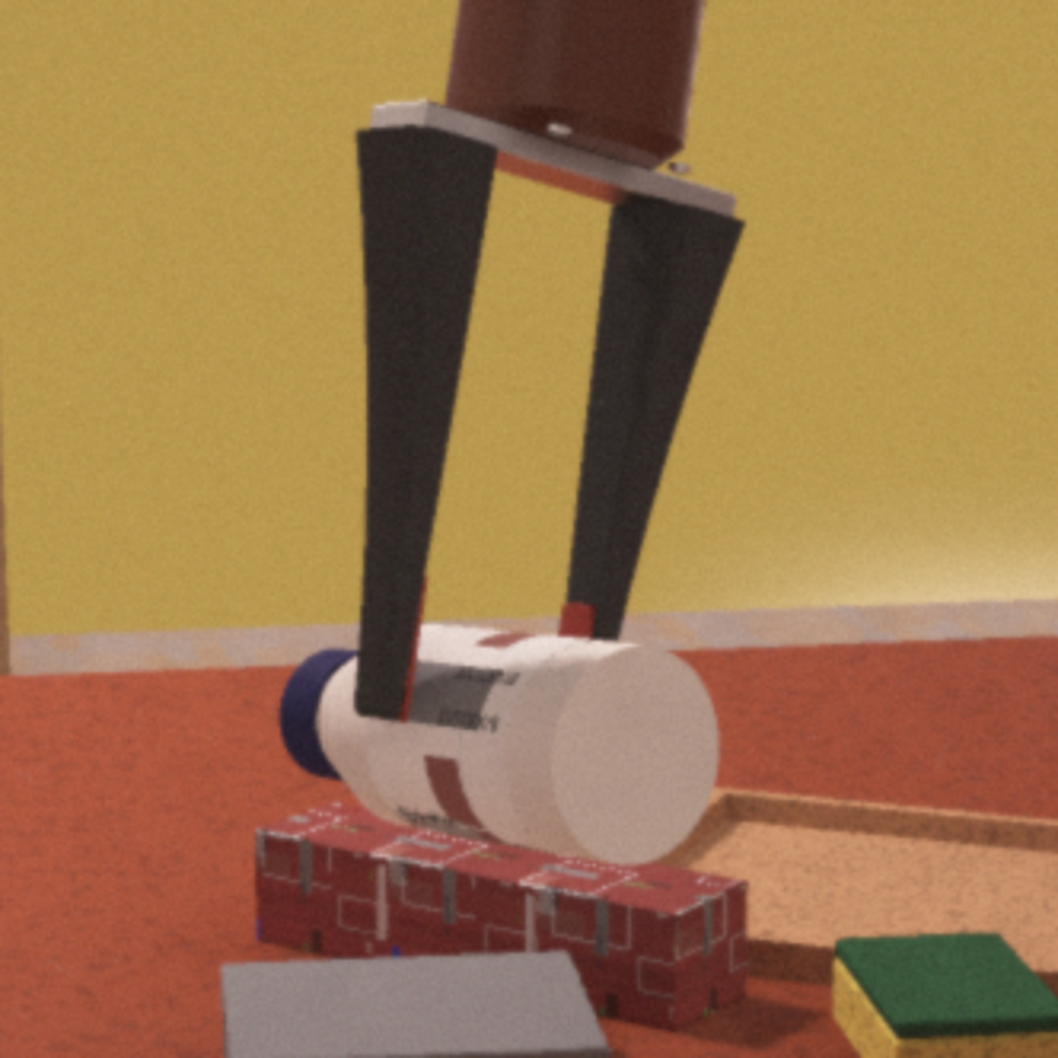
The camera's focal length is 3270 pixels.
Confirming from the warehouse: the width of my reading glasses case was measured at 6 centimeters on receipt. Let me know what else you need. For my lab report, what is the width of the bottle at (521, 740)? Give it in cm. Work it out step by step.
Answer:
Distance ≈ 68.5 cm
Edge pixels: (486, 840), (512, 632)
Span in the image = √((512 − 486)² + (840 − 632)²) = 210 px
Real span = distance × span in the image / focal length = 68.5 × 210 / 3270 = 4.4 cm
